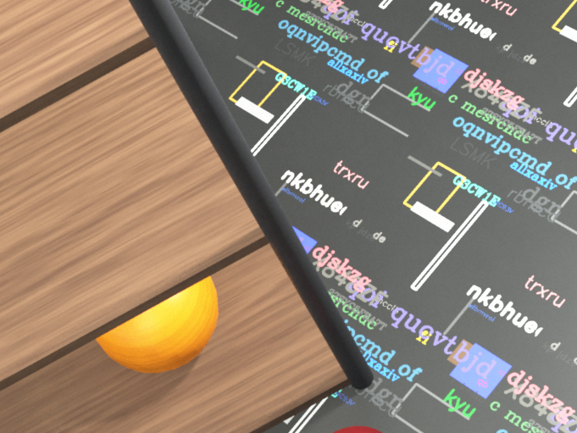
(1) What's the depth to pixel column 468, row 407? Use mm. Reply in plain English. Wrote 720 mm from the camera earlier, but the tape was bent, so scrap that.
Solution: The depth of pixel column 468, row 407 is 982 mm.
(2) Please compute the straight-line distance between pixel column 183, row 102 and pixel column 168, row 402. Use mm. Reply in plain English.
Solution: A straight line from pixel column 183, row 102 to pixel column 168, row 402 would be 206 mm long.
